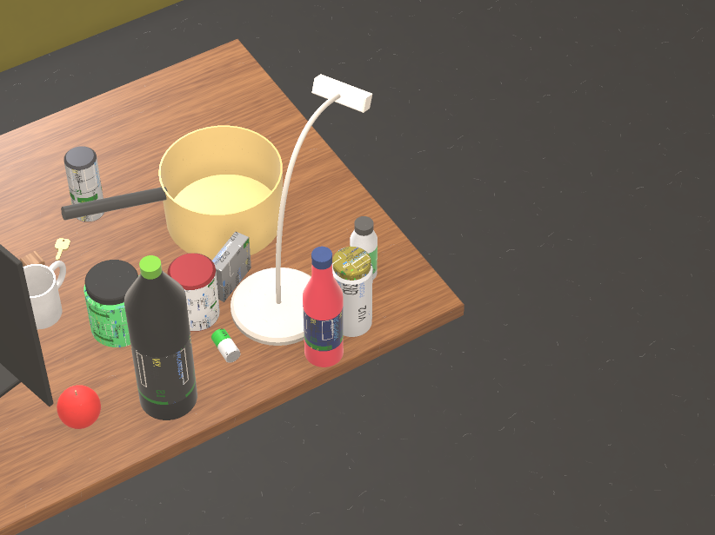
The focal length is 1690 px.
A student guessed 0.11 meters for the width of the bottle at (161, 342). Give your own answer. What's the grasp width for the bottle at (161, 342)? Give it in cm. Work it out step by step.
Depth ≈ 241.0 cm
Endpoints: (130, 342), (190, 333)
Size in pixels = √((190 − 130)² + (342 − 333)²) = 61 px
True size = depth × size in pixels / focal length = 241.0 × 61 / 1690 = 8.7 cm
